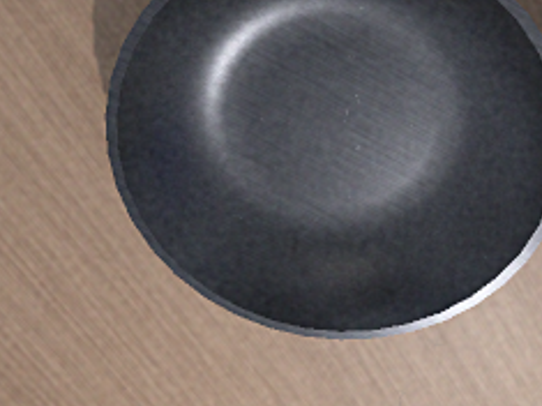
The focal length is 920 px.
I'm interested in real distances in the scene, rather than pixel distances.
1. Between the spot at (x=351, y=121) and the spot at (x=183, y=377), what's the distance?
4.5in
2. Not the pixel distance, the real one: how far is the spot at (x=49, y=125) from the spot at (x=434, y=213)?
4.6in
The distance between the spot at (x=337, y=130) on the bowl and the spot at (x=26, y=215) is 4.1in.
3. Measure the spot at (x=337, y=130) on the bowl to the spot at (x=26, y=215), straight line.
4.1in
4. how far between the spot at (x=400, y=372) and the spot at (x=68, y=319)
4.4in
